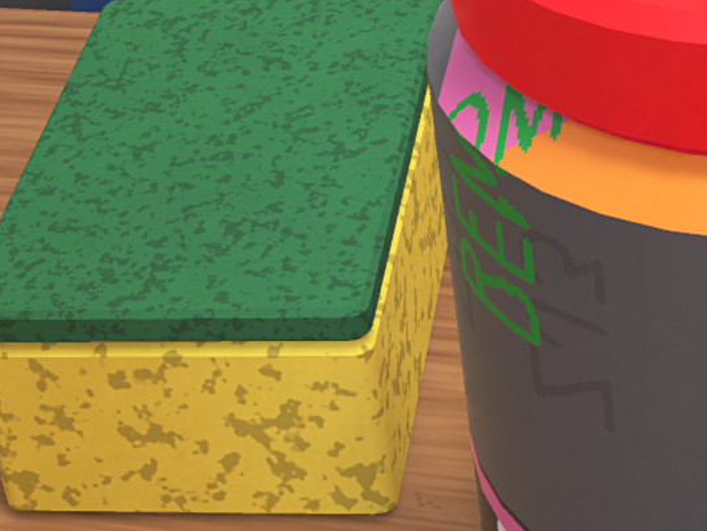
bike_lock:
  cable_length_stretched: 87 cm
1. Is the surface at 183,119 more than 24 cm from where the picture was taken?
Yep
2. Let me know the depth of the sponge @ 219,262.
33 cm
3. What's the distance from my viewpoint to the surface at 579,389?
22 cm
